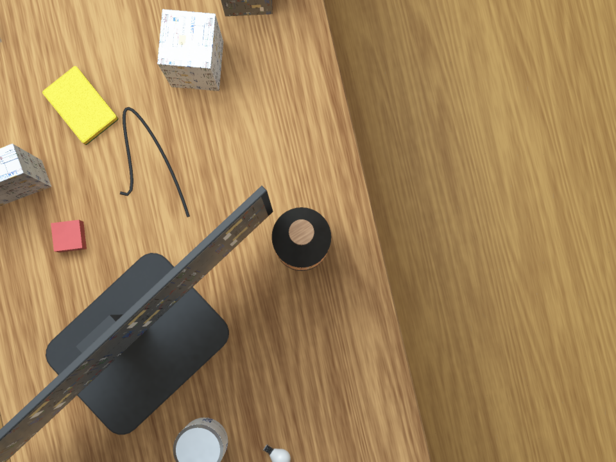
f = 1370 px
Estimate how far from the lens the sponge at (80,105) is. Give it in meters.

1.9 meters.

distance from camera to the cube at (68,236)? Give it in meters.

1.9 meters.

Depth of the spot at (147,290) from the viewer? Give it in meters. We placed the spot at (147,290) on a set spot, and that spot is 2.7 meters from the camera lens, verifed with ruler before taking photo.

2.7 meters.

